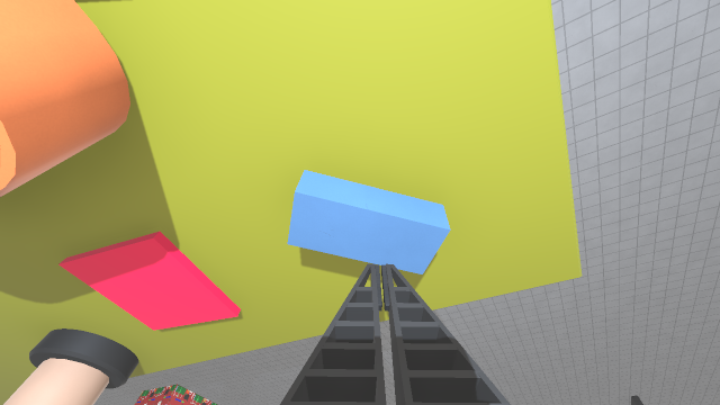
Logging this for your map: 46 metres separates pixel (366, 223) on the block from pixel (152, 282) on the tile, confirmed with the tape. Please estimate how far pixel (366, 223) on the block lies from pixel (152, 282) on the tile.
About 0.18 metres, going by the photo. Is 46 metres a typo?

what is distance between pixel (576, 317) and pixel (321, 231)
It's about 1.828 metres.

